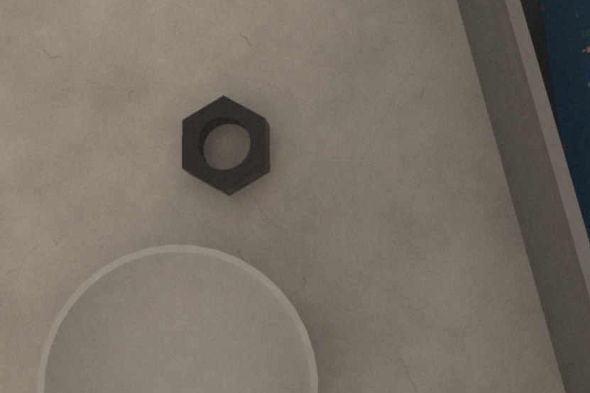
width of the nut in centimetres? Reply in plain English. Approximately 4.4 cm.
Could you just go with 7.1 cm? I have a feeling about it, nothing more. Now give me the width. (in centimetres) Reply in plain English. Somewhere near 4.4 cm.
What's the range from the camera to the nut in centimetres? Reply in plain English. Roughly 66 cm from the viewpoint.
